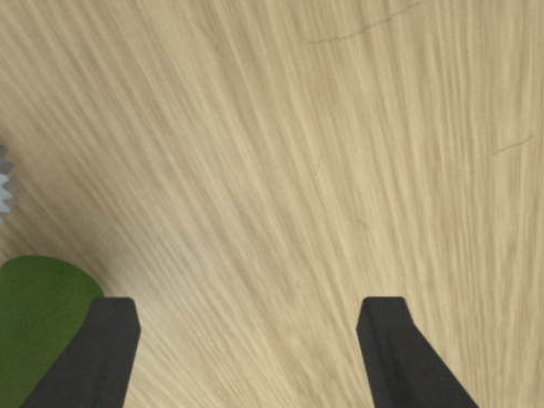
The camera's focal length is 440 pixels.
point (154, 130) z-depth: 14.5 cm.
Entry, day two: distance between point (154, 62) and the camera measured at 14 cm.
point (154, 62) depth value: 14 cm.
